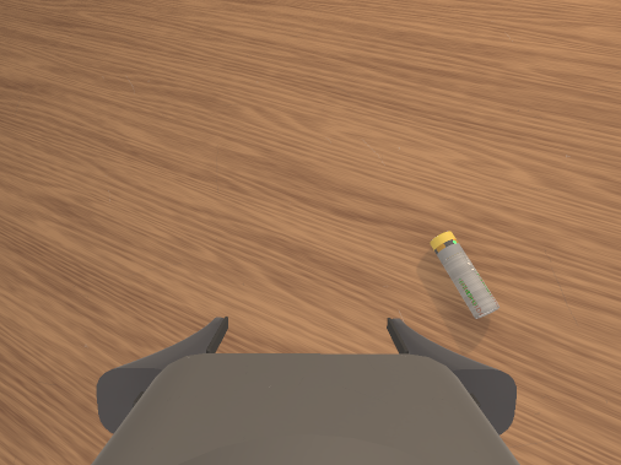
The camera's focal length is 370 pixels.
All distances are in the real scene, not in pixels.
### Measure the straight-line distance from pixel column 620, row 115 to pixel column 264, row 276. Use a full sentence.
A straight line from pixel column 620, row 115 to pixel column 264, row 276 would be 10.1 in long.

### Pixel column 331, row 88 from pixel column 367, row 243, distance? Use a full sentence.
Pixel column 331, row 88 and pixel column 367, row 243 are 5.4 in apart.

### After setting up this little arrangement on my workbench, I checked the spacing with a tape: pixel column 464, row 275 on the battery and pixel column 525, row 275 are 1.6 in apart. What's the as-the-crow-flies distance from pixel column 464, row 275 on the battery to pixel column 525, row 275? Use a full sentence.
From pixel column 464, row 275 on the battery to pixel column 525, row 275 it is 1.6 in.

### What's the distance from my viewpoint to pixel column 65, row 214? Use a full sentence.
The camera sees pixel column 65, row 214 at a depth of 11.6 in.

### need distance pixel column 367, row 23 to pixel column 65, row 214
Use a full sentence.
Going straight from pixel column 367, row 23 to pixel column 65, row 214 covers 12 in.

